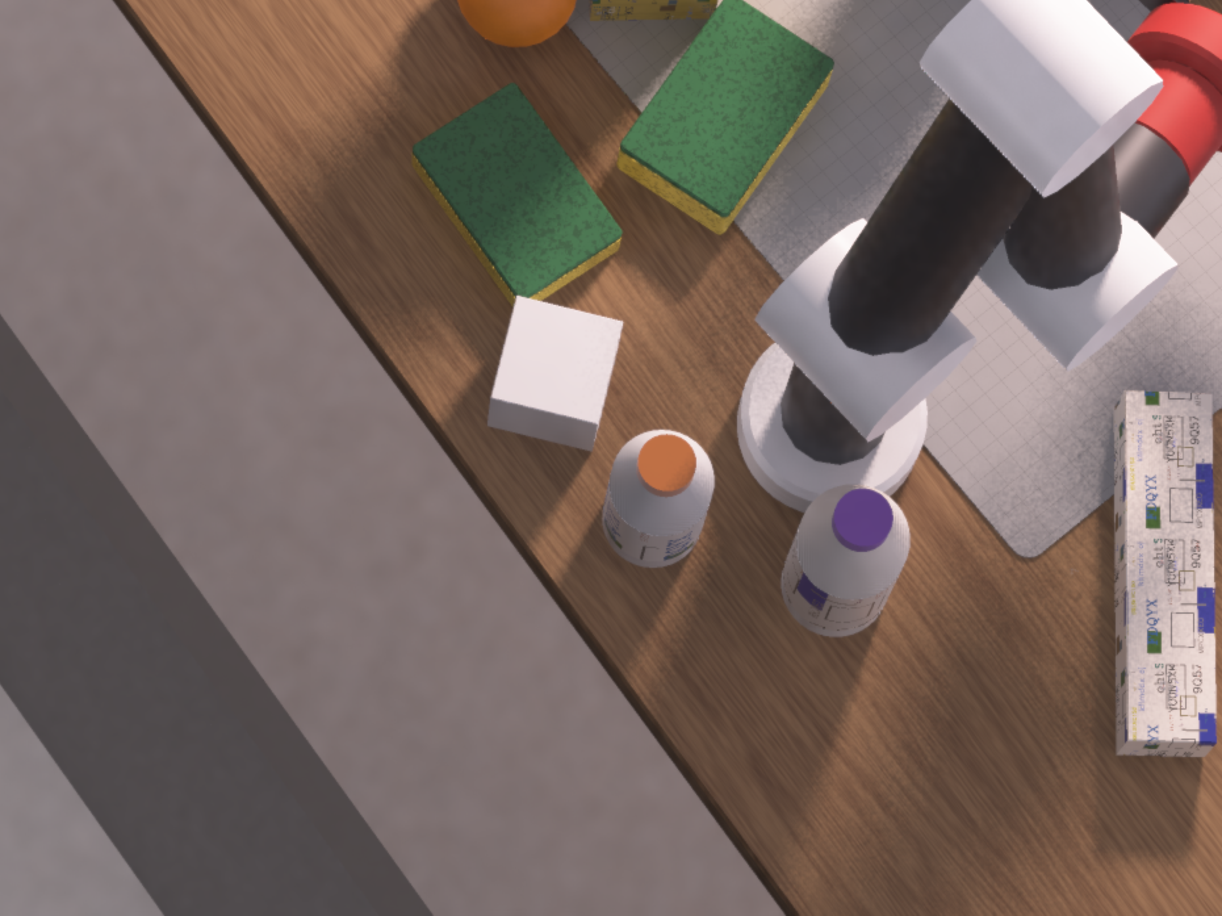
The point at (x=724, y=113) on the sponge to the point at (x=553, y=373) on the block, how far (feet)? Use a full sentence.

The distance from the point at (x=724, y=113) on the sponge to the point at (x=553, y=373) on the block is 0.6 feet.

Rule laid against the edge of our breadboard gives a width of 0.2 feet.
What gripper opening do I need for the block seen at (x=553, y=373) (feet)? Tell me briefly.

For the block seen at (x=553, y=373), the width is 0.2 feet.

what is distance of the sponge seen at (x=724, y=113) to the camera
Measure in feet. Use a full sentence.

Relative to the camera, the sponge seen at (x=724, y=113) sits at a depth of 8.9 feet.

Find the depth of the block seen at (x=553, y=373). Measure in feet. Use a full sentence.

The camera depth at the block seen at (x=553, y=373) is 8.7 feet.

